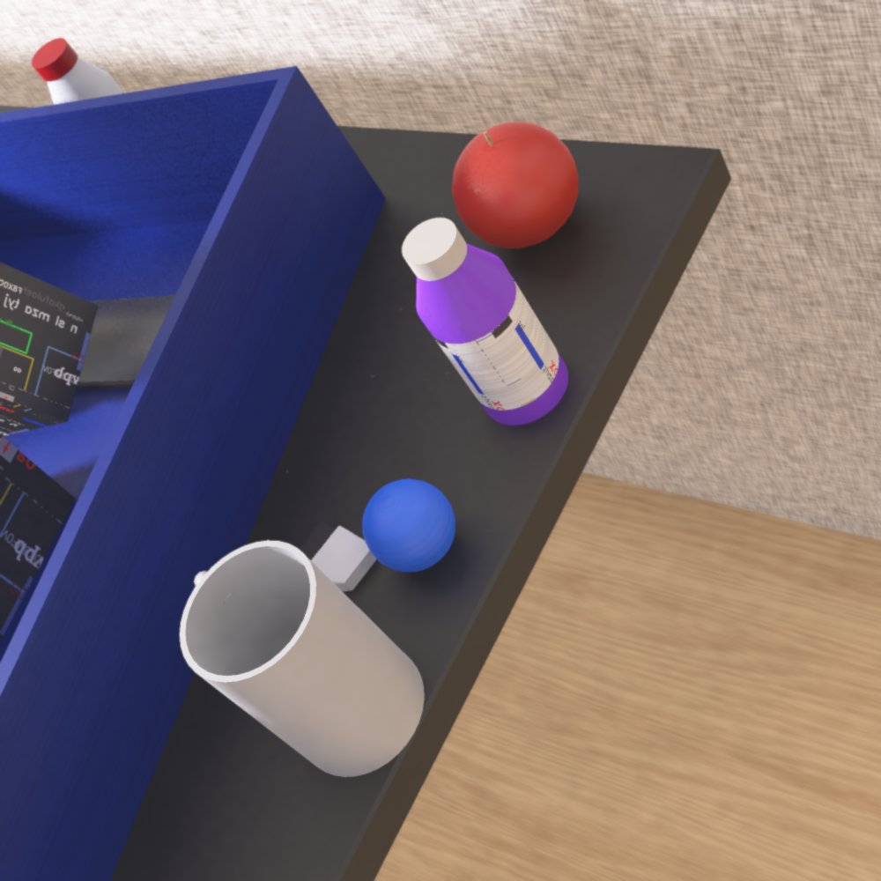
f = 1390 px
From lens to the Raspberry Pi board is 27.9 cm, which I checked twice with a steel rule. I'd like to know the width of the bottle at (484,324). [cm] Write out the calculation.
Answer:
Distance ≈ 72.3 cm
Edges: (441, 346), (521, 293)
Size in pixels = sqrt((521 - 441)^2 + (346 - 293)^2) = 96 px
Real size = distance * size in pixels / focal length = 72.3 * 96 / 1390 = 5.0 cm
